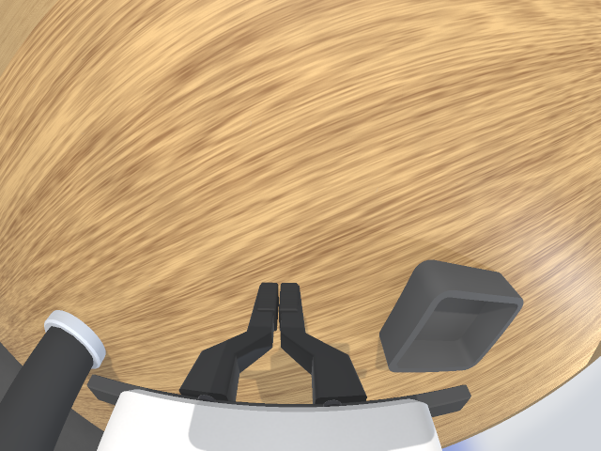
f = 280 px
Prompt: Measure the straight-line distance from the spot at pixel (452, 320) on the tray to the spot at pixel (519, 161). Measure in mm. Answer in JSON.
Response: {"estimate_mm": 163}

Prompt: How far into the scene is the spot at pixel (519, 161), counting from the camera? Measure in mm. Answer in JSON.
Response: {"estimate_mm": 172}

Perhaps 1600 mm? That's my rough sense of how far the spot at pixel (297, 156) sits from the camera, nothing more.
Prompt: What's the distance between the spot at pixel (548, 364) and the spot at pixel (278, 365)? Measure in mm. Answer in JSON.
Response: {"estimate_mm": 499}

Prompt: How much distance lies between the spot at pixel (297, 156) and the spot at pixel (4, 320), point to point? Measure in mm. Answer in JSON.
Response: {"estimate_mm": 550}

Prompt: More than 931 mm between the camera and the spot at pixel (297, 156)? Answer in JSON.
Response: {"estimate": false}

